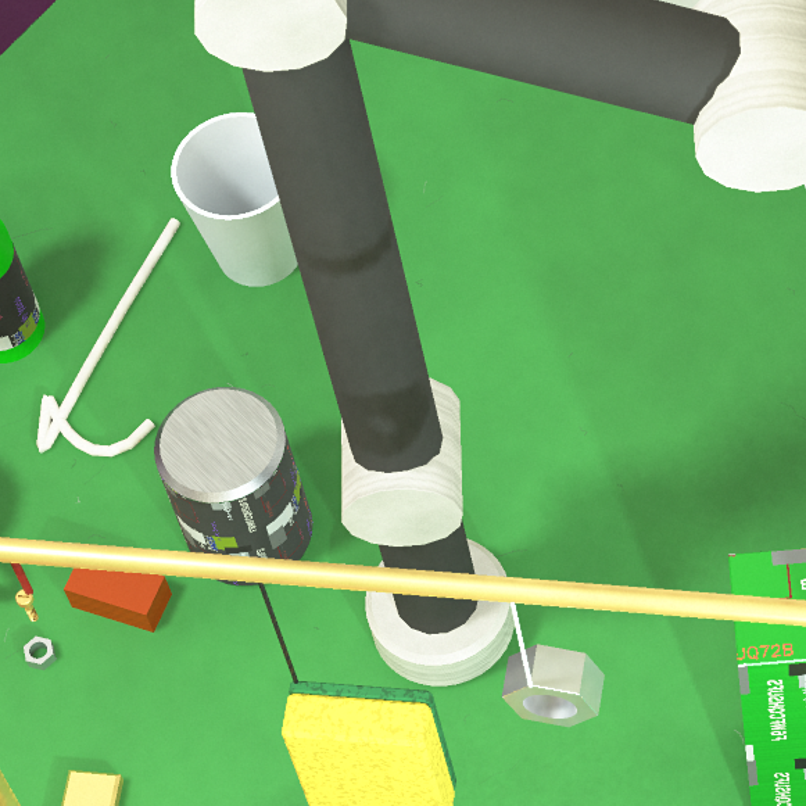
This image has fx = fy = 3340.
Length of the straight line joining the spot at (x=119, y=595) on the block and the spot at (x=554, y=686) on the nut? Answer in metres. 0.48 meters
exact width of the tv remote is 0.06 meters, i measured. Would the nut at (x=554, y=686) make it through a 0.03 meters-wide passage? No
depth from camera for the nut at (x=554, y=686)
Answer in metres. 1.49 meters
